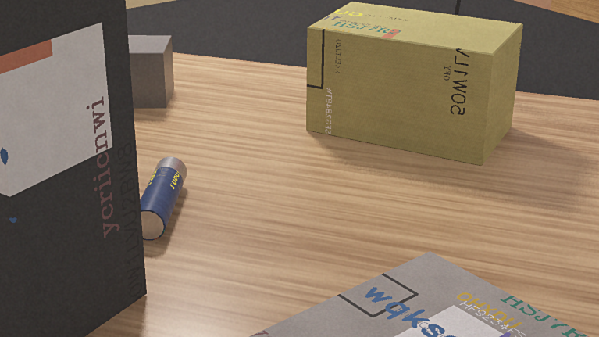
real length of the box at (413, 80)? 13 cm
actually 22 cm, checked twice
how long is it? 22 cm
